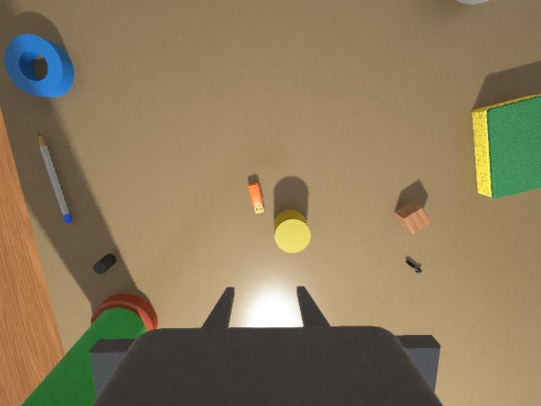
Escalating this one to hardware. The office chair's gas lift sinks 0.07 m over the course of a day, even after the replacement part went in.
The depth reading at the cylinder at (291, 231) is 0.33 m.
